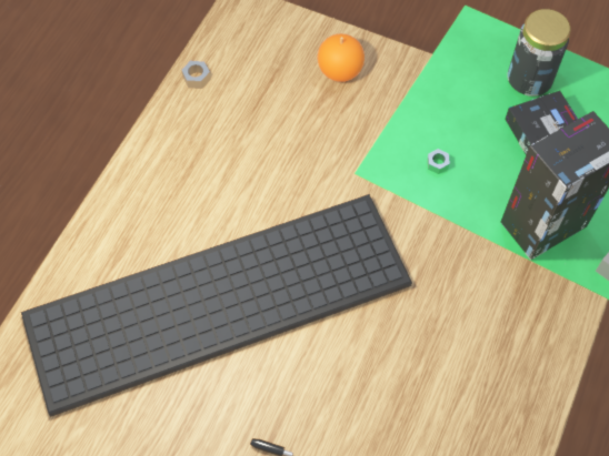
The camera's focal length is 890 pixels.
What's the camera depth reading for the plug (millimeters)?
About 962 mm
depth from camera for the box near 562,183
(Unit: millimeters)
About 929 mm
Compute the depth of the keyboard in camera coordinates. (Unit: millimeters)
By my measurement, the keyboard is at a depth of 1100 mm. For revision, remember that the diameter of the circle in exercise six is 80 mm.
1100 mm
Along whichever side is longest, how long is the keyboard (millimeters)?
About 462 mm
